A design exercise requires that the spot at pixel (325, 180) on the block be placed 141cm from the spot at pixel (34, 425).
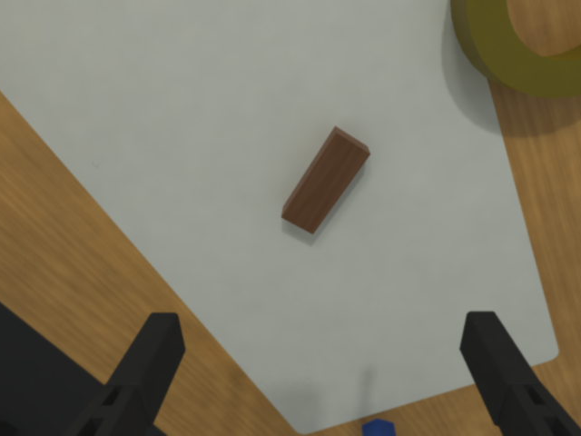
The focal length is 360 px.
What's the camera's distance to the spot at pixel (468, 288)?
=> 27cm
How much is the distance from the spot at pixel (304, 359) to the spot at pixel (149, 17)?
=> 28cm
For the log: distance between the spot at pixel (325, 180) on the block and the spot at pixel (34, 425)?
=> 175cm
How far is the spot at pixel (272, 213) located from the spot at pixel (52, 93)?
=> 15cm
